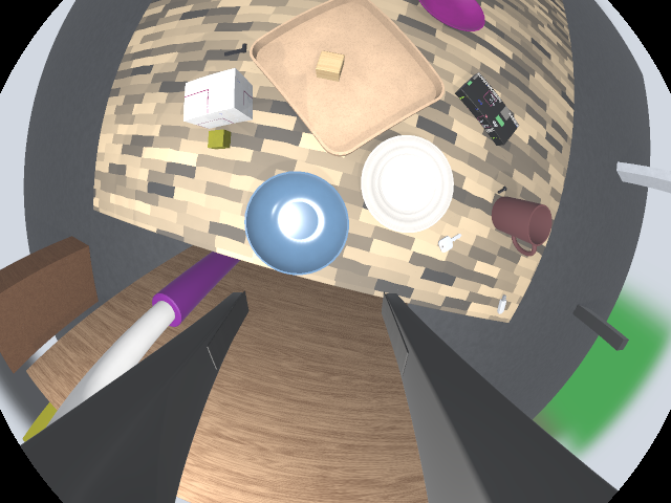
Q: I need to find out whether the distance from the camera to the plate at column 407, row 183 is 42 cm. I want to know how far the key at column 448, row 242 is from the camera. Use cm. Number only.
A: 38.9
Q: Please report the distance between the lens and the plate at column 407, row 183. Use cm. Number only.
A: 35.5
